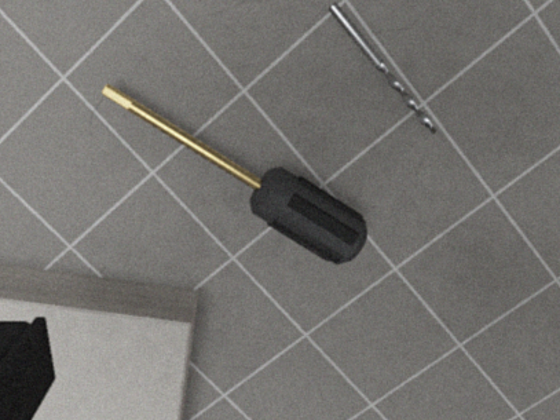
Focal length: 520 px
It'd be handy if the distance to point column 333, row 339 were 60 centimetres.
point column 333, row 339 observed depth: 21.4 centimetres.
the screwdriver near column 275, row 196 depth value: 17.4 centimetres.
